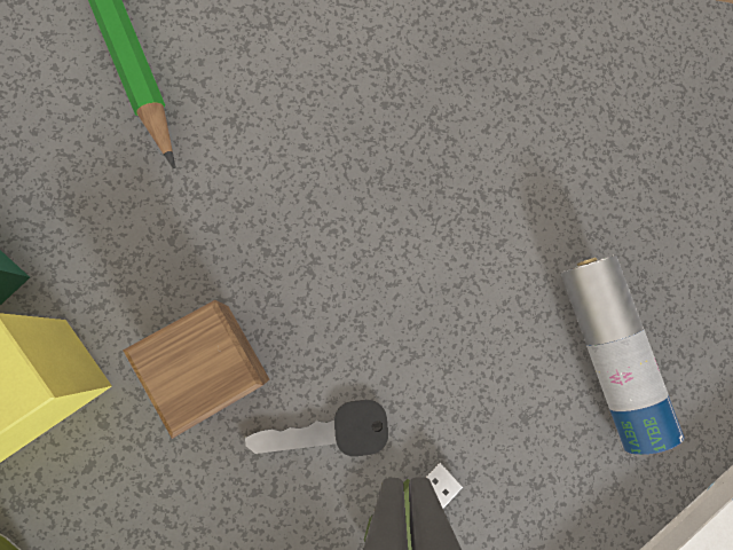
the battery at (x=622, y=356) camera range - 18.8 centimetres
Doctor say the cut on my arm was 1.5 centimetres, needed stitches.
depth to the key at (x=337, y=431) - 19.1 centimetres
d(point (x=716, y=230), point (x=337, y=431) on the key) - 17.4 centimetres
